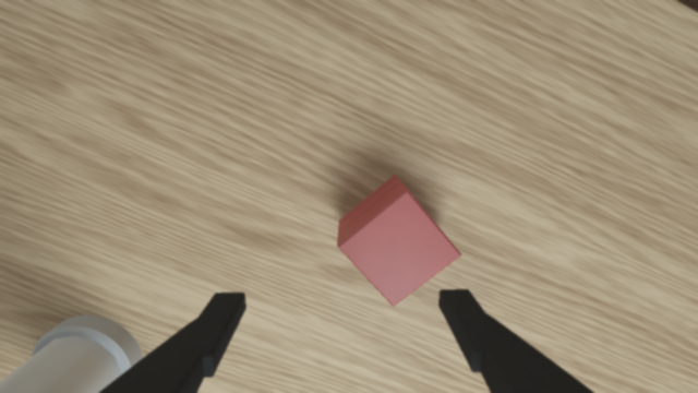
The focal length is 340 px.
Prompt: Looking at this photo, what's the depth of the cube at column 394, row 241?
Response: About 23.6 centimetres

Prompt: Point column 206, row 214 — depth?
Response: About 29.5 centimetres

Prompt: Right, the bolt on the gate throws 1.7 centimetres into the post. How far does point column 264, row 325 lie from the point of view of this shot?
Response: About 32.1 centimetres

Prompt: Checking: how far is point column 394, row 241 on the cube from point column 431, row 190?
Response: About 7.7 centimetres

